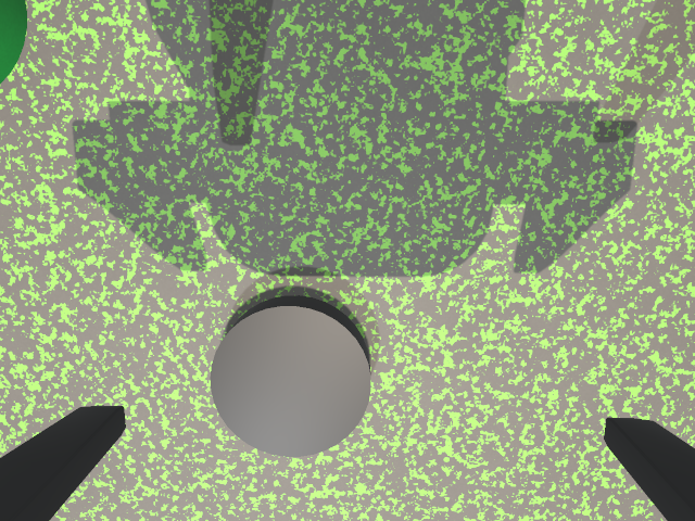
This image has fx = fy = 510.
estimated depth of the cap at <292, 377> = 14.7 centimeters
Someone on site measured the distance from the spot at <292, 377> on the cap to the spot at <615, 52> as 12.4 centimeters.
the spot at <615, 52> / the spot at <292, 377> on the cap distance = 12.4 centimeters
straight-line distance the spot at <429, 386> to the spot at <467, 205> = 5.6 centimeters
